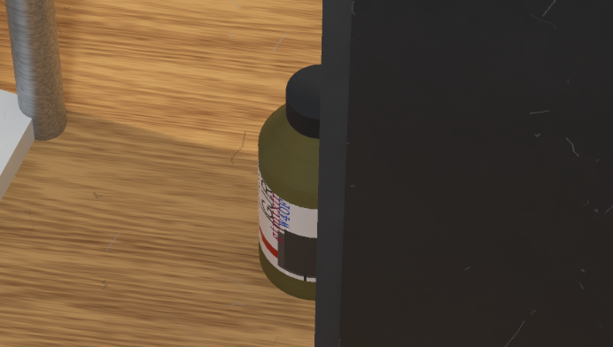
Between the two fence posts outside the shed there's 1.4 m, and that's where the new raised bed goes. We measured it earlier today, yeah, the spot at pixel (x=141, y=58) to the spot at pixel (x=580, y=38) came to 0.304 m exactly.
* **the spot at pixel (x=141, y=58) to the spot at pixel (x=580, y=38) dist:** 0.304 m
